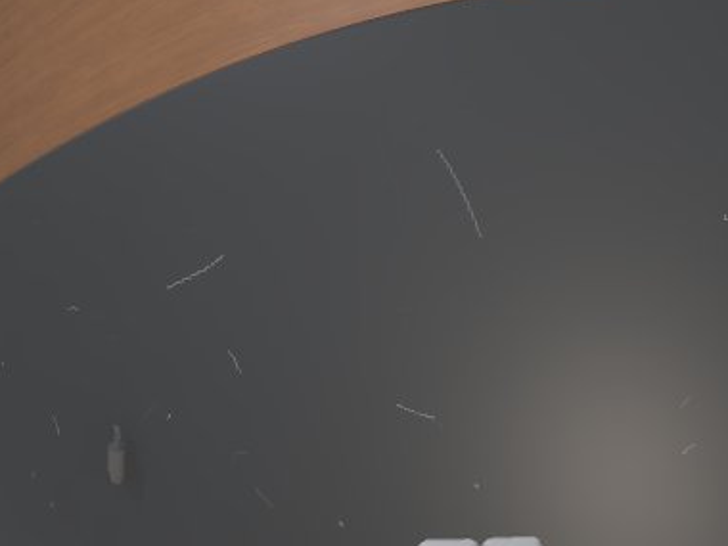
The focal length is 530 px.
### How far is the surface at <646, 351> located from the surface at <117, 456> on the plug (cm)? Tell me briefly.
Around 24.7cm, point to point.

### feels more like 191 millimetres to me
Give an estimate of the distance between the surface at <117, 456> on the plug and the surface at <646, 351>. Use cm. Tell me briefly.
Around 24.7cm.

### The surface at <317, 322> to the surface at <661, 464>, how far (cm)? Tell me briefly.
Looks like 15.4cm.

